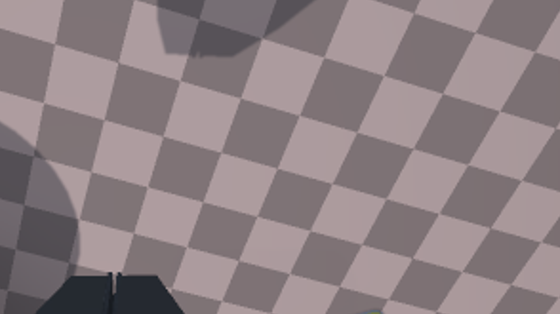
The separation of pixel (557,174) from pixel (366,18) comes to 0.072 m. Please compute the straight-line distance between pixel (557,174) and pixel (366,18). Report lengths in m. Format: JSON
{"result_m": 0.072}

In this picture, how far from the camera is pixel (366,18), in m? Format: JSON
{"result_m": 0.153}

